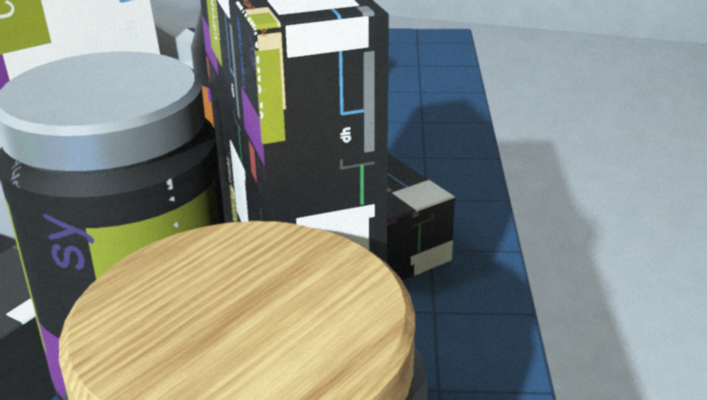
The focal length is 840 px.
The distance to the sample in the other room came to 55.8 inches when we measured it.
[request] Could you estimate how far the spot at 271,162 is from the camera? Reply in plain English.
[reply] Close to 8.2 inches.
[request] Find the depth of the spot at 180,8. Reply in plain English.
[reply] Estimated at 119.1 inches.
